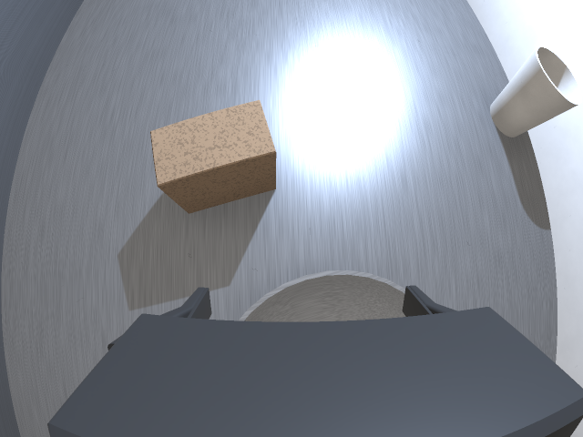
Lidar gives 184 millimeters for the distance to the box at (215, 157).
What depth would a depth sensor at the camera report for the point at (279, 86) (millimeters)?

roughly 288 millimeters

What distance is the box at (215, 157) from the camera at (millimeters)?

184 millimeters

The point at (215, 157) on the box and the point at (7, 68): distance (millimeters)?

roughly 513 millimeters

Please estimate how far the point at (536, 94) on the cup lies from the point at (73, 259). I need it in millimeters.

roughly 501 millimeters

